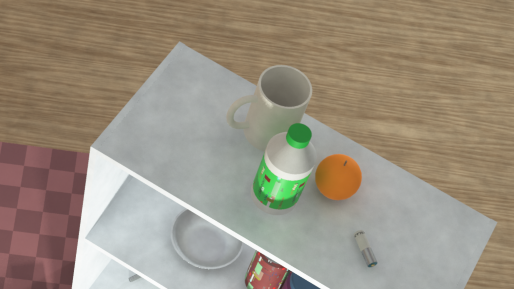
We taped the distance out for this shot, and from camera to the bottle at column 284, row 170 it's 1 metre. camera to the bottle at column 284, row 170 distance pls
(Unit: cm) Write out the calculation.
Depth = 100.0 cm (your figure)
No estimate is needed, so the answer is 100.0 cm.
